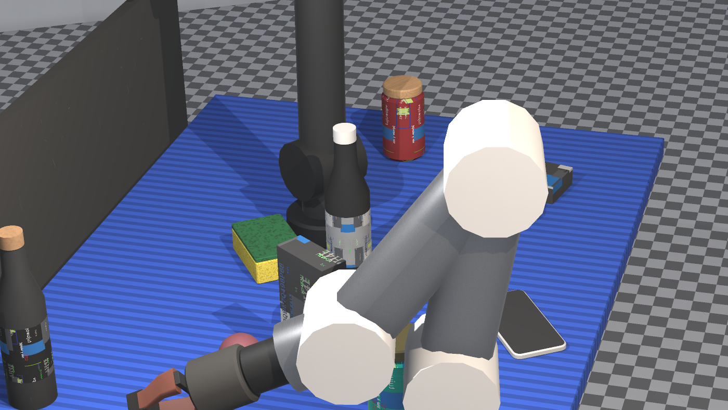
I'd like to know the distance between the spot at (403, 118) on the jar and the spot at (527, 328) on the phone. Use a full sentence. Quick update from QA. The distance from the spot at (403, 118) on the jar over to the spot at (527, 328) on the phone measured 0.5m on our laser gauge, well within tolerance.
The 3D distance between the spot at (403, 118) on the jar and the spot at (527, 328) on the phone comes to 0.5m.

